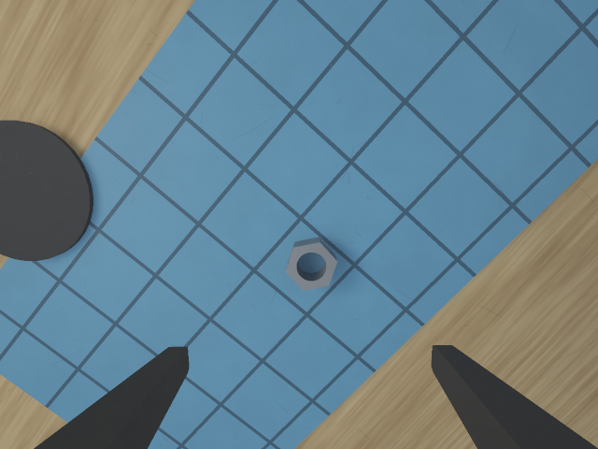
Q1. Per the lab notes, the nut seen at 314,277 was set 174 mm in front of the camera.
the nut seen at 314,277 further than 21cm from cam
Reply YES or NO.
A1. NO

